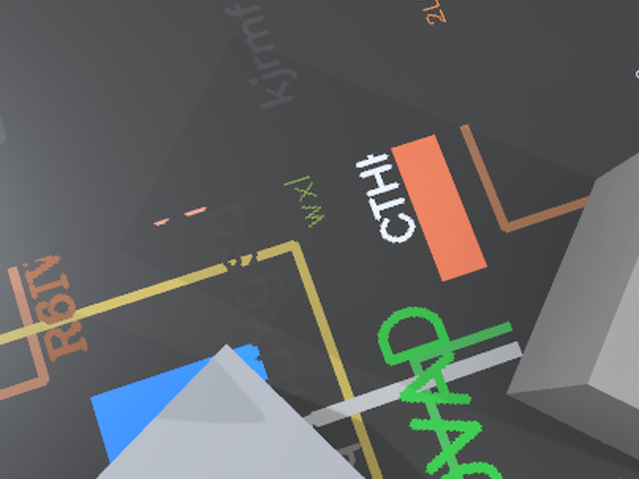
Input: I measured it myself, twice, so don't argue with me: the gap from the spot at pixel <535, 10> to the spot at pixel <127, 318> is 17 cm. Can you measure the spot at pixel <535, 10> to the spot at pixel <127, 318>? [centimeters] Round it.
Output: 17 cm
